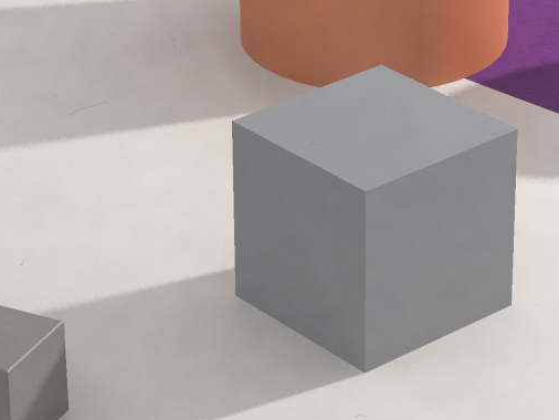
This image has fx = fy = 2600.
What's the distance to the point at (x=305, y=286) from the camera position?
Roughly 0.64 m
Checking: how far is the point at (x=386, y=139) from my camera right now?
Roughly 0.63 m
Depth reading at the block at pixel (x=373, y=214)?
Roughly 0.61 m
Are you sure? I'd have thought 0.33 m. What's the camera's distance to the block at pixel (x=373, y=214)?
Roughly 0.61 m
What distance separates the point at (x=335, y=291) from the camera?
Roughly 0.63 m
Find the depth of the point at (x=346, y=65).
Roughly 0.76 m
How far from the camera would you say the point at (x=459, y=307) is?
Roughly 0.64 m
